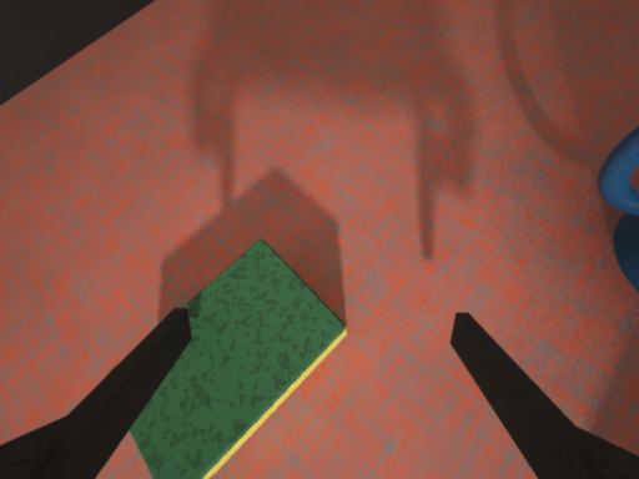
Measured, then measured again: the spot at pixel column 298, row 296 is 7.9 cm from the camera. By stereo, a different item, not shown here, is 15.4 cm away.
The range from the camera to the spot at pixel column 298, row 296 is 7.9 cm.
